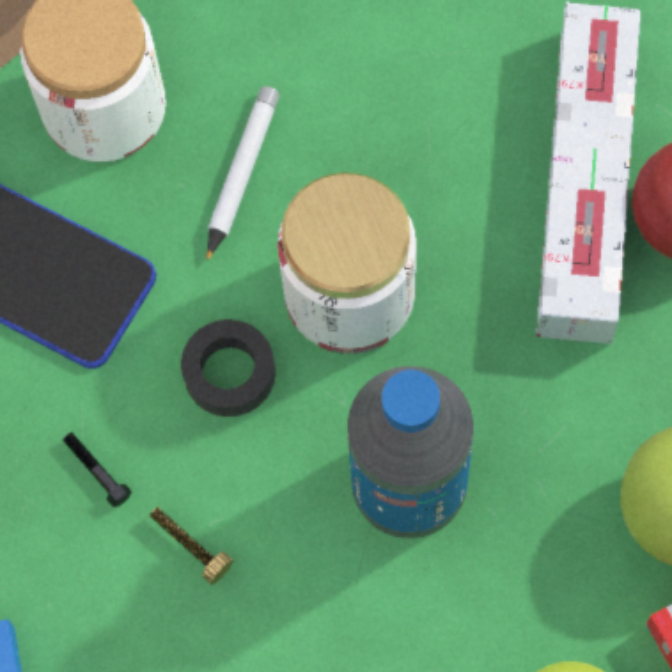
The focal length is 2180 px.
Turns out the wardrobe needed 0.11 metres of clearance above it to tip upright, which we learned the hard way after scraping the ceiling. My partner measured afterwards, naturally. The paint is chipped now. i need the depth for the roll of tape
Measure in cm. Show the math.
Physical span ~ 5.4 cm
Edges: (181, 367), (273, 367)
Span in the image = 273 - 181 = 92 px
Depth = focal length * physical span / span in the image = 2180 * 5.4 / 92 = 128.0 cm
